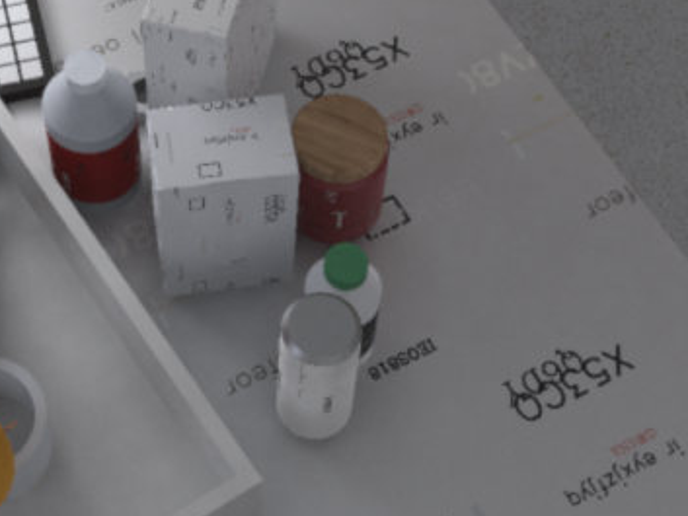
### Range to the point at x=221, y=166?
1184 mm

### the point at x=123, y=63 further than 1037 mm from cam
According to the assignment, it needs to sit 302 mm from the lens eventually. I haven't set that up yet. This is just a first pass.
yes

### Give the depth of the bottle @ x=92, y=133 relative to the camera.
1249 mm

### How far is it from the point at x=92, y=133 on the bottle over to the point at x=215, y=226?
113 mm

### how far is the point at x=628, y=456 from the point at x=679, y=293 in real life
138 mm

